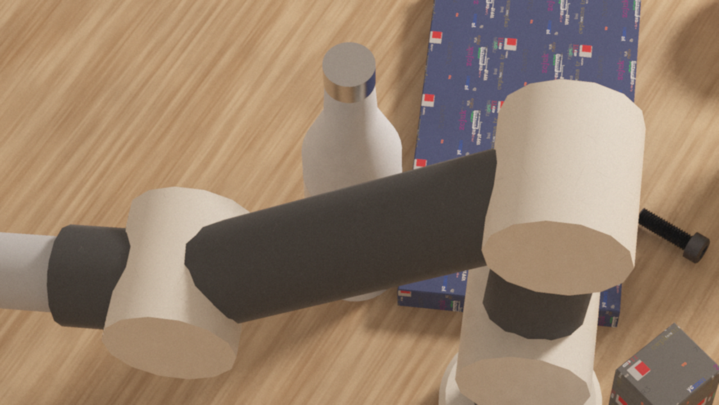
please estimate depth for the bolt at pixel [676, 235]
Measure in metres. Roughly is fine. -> 1.4 metres
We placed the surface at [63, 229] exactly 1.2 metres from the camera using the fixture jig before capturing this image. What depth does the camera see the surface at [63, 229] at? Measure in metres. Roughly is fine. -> 1.2 metres
